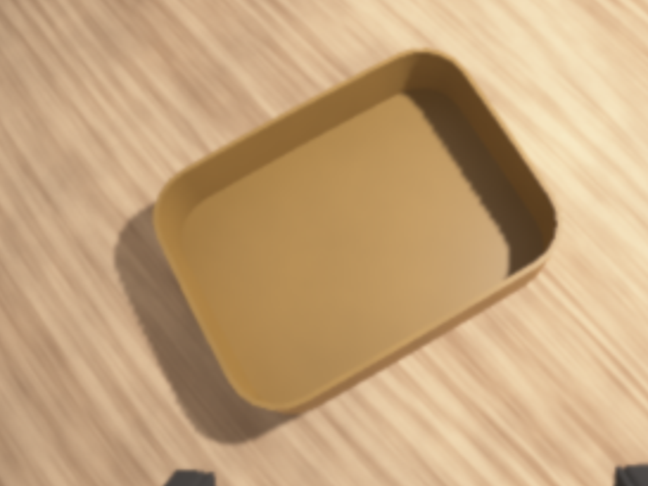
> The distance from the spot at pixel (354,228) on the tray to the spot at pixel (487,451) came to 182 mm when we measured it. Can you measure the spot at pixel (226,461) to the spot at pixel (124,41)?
approximately 355 mm
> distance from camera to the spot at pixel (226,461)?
approximately 487 mm
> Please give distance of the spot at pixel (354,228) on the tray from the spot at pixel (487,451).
182 mm
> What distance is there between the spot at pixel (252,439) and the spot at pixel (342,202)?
approximately 180 mm
